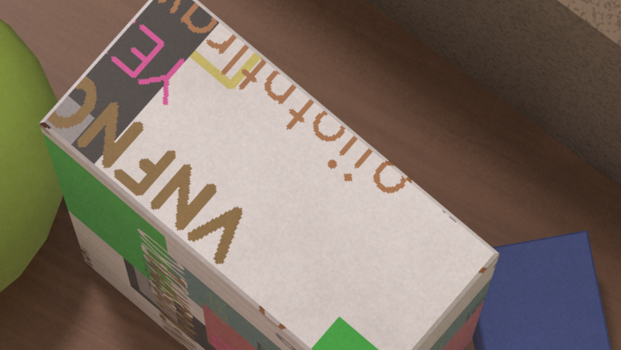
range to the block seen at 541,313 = 0.864 m
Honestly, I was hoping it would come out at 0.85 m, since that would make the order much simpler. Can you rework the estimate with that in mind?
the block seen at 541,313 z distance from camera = 0.864 m
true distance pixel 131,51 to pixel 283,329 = 0.064 m
